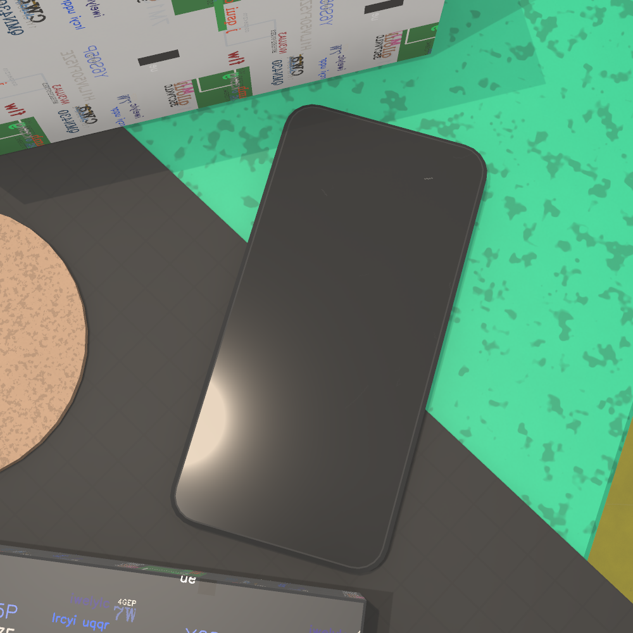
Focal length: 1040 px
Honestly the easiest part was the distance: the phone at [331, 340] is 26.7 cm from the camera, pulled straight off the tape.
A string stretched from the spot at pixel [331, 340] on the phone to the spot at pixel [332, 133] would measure 5.6 cm.
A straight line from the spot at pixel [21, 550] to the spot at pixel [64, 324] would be 5.8 cm long.
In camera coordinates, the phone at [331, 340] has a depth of 26.7 cm.
